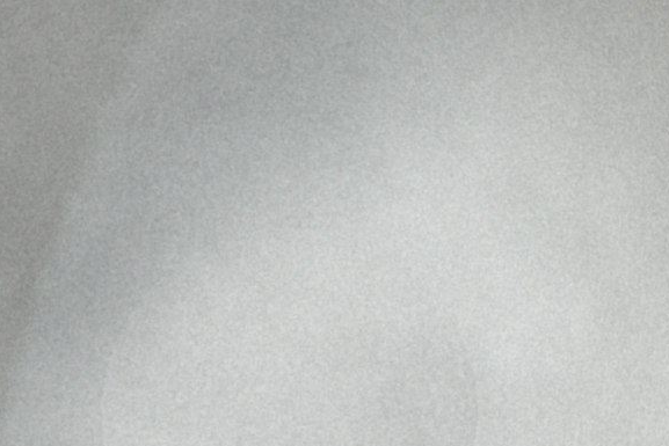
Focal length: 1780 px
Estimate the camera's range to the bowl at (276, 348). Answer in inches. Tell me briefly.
9.6 inches or so.
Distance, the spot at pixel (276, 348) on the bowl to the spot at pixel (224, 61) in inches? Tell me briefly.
Around 1.6 inches, point to point.
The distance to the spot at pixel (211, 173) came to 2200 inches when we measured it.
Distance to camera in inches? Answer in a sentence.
It looks closer to 9.8 inches, so I'd double-check that 2200 inches.
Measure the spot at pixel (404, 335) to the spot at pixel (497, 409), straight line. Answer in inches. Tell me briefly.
Estimated: 0.6 inches.
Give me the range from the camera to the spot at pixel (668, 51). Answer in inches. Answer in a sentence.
That's 8.6 inches.
